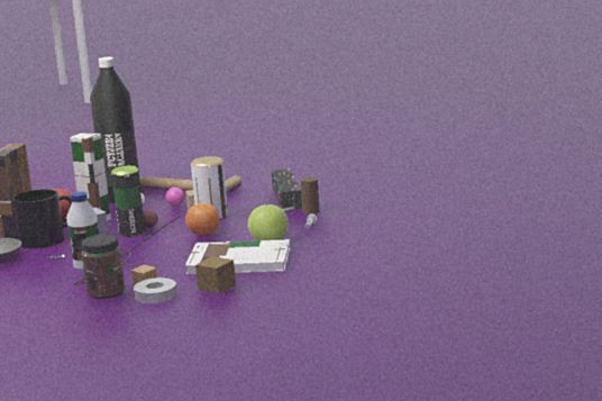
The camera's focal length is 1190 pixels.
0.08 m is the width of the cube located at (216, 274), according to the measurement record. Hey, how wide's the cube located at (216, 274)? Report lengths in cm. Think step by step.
Physical size ≈ 8.0 cm (from the question)
Answer: 8.0 cm
